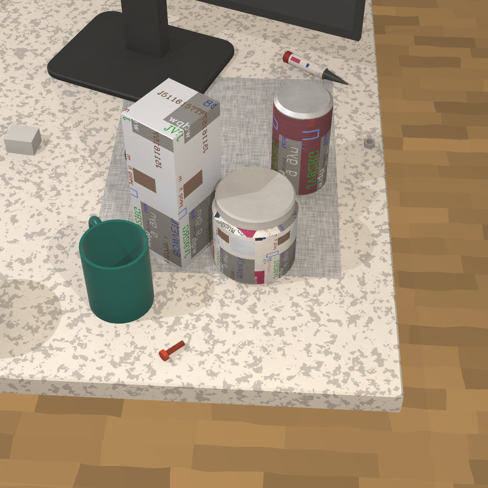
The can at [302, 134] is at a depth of 38.3 inches.
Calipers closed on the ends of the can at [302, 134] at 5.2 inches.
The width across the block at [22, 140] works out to 1.7 inches.
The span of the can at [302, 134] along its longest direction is 5.2 inches.
